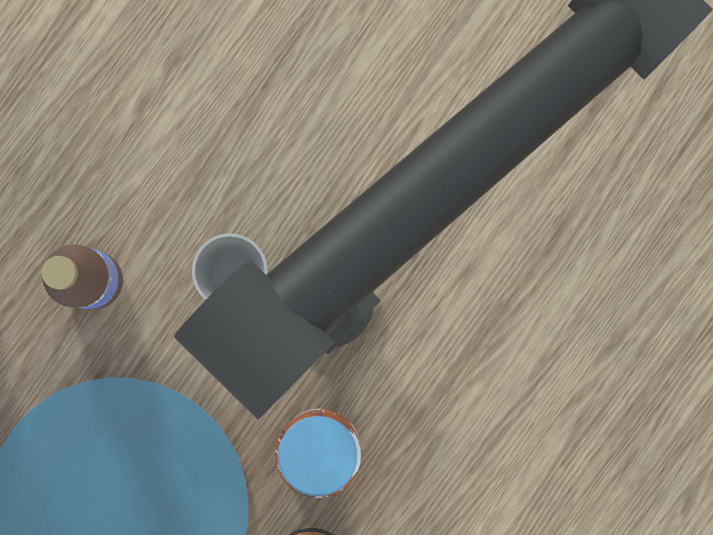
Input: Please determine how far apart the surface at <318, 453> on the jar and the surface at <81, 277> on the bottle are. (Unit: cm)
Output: 28 cm.
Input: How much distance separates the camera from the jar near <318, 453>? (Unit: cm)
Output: 182 cm.
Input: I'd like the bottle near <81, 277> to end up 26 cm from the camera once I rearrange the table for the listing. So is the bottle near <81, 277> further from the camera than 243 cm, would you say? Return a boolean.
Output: False
